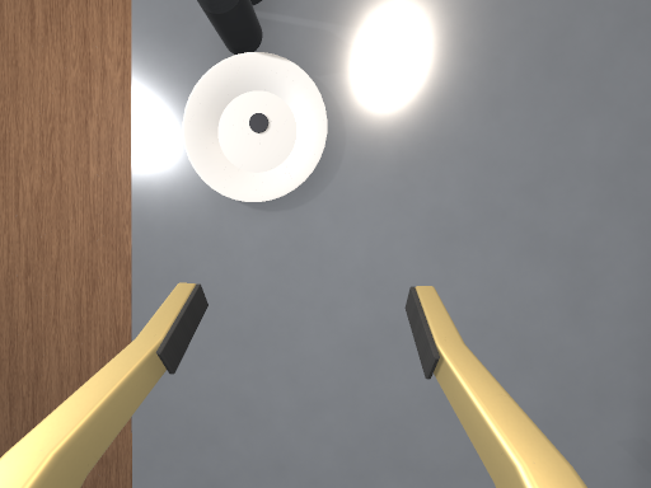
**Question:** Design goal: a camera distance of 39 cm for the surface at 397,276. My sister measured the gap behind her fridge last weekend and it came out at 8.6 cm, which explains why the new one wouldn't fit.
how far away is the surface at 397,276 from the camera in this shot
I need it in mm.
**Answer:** Its depth is about 331 mm.

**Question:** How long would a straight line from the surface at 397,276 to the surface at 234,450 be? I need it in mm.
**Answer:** Estimated: 316 mm.

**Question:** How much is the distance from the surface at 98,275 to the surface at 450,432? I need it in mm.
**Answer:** Approximately 1309 mm.

